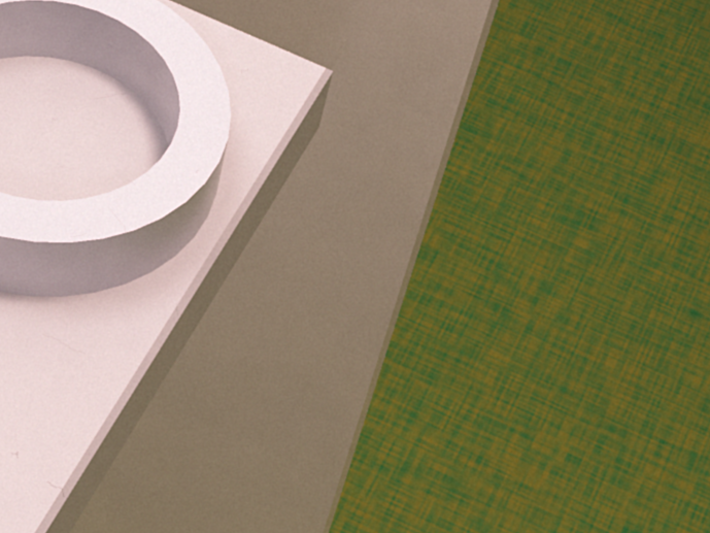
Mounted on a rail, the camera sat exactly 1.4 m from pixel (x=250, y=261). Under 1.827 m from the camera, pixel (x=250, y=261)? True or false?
true
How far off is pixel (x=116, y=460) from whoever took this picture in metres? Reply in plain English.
Depth: 1.611 m.
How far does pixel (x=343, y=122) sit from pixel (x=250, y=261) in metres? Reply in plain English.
I get 0.151 m.
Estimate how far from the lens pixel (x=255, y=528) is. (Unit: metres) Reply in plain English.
It's 1.602 m away.
